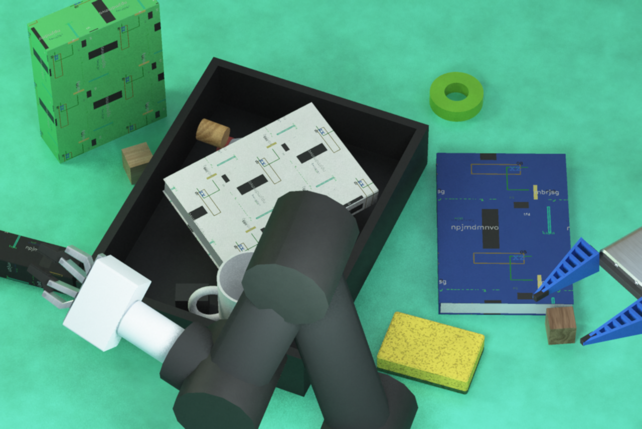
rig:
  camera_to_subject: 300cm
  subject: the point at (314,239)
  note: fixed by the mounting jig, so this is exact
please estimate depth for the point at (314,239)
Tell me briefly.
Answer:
That's 300cm.
